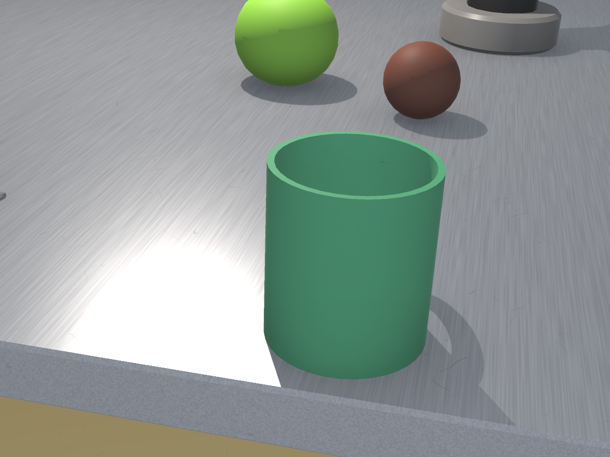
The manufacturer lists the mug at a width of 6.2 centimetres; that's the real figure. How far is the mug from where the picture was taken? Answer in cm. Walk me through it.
Actual span ≈ 6.2 cm (from the question)
Opposite edges: (264, 246), (434, 263)
Apparent span = √((434 - 264)² + (263 - 246)²) = 171 px
Focal length ≈ 850 px
Distance = focal length · actual span / apparent span = 850 · 6.2 / 171 = 30.8 cm
